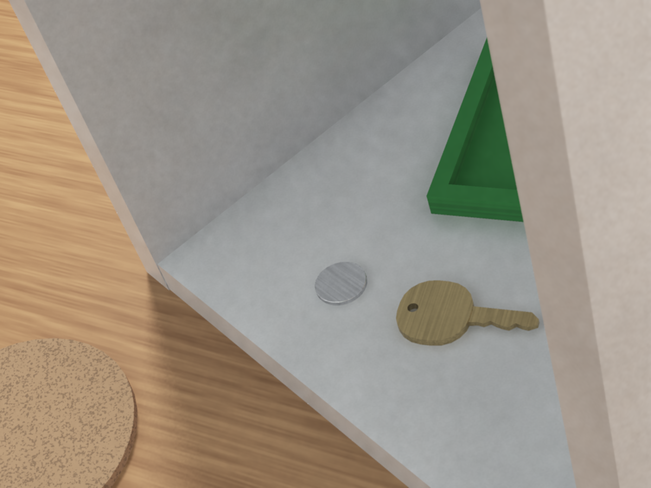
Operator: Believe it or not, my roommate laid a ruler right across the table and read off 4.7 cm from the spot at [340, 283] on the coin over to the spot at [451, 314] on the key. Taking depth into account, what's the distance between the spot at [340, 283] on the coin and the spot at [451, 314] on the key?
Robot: 4.7 cm
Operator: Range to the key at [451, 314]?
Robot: around 50 cm
